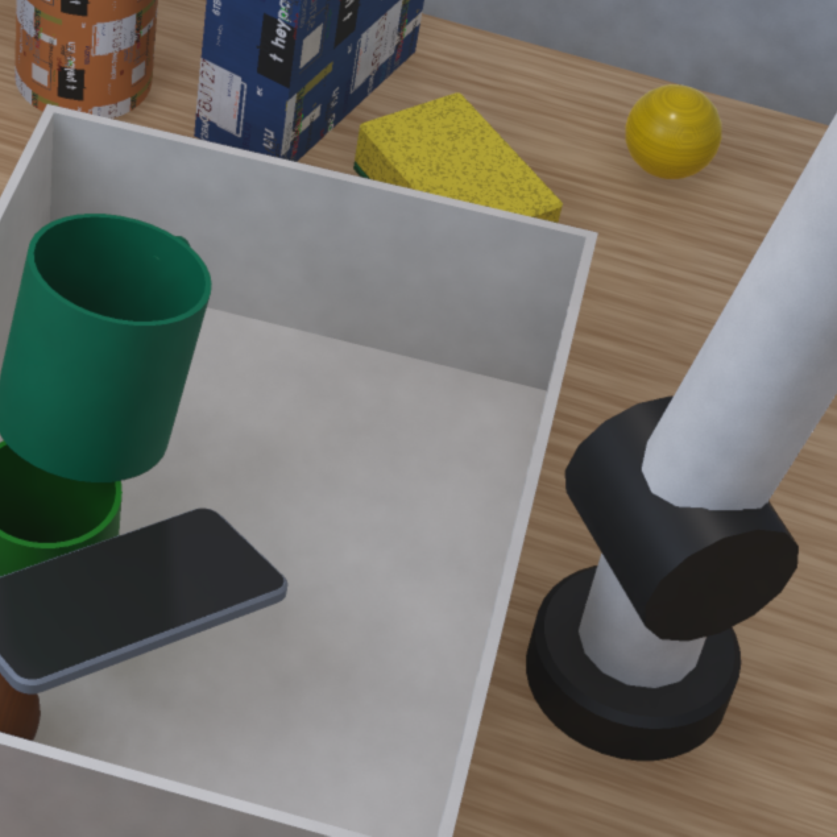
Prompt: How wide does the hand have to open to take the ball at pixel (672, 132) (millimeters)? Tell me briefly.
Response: 55 mm or so.

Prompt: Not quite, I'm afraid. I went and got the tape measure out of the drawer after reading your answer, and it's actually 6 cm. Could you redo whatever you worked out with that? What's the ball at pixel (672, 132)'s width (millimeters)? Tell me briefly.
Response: 60 mm

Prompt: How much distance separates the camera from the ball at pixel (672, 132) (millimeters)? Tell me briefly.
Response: The depth is 1564 mm.

